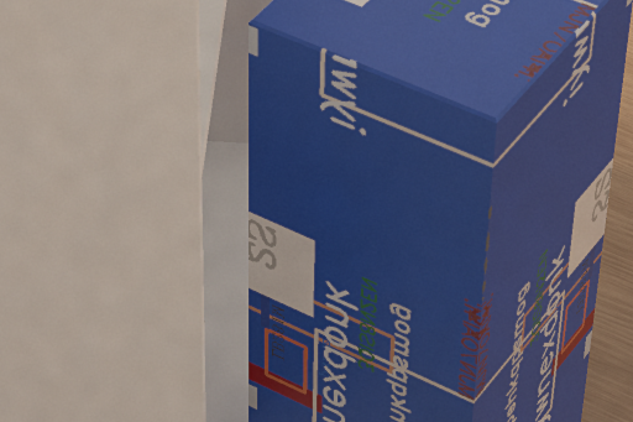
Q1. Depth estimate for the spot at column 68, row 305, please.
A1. 55.2 cm.

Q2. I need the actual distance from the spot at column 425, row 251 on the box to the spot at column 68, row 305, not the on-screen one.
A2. 13.8 cm.

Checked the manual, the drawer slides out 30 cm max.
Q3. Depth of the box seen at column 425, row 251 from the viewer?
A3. 66.3 cm.

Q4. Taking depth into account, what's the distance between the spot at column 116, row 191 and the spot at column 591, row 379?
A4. 35.3 cm.

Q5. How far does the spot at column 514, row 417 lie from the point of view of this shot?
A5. 72.3 cm.

